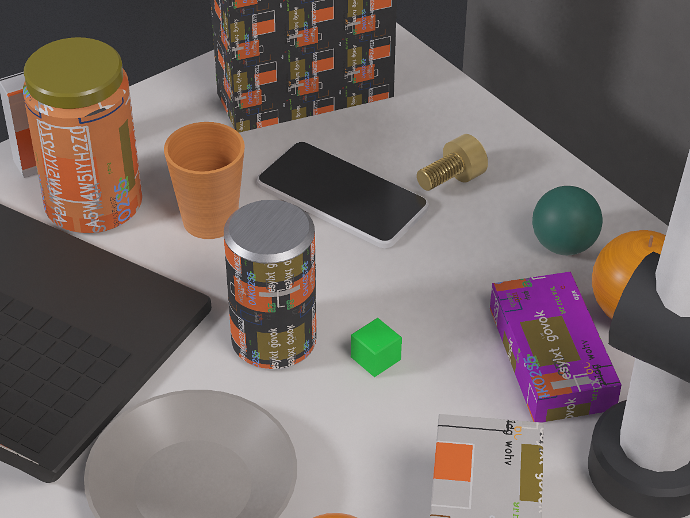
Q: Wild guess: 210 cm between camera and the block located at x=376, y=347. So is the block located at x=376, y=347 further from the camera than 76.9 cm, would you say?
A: Yes
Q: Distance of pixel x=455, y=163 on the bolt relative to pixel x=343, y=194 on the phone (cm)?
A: 9.9 cm
